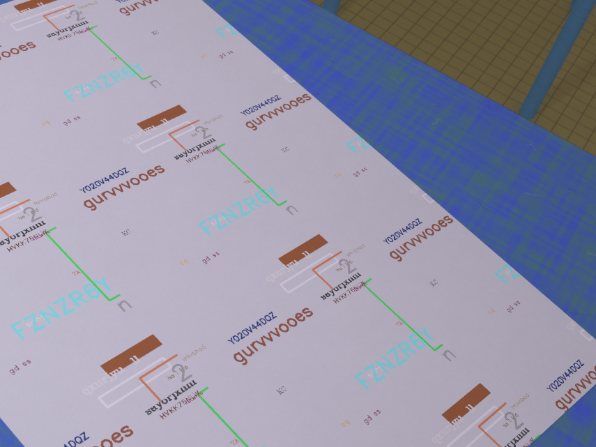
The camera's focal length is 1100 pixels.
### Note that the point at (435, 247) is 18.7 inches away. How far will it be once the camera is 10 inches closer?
8.7 inches

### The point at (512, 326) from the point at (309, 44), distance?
7.1 inches

